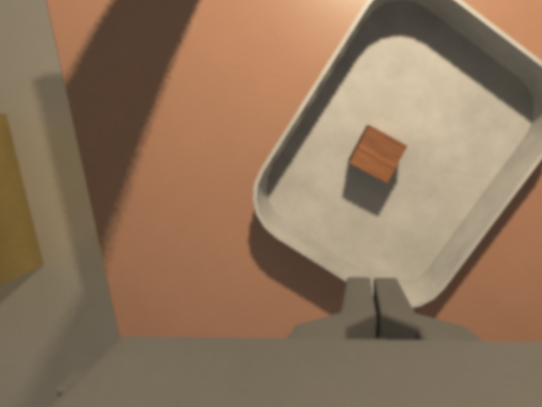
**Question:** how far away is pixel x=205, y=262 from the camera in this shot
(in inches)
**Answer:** 20.3 inches

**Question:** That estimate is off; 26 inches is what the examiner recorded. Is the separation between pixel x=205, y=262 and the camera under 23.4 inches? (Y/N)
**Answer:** N

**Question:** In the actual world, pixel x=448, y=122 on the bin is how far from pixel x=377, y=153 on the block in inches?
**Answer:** 5.1 inches

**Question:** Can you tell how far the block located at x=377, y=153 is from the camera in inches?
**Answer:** 20.7 inches

